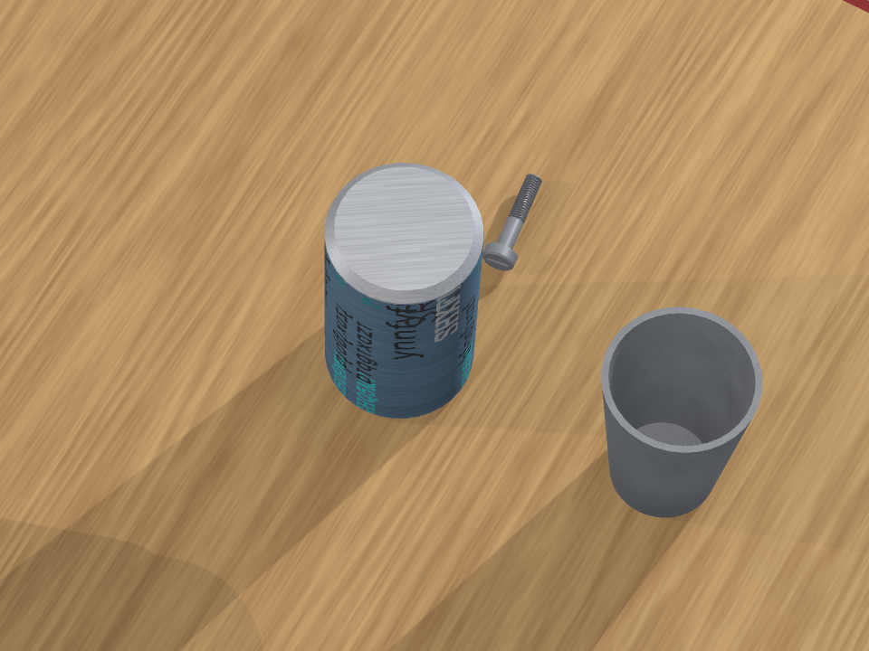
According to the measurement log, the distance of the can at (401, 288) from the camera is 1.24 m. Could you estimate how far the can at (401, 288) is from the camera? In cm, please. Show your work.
Depth ≈ 124.0 cm (as stated)
Answer: 124.0 cm
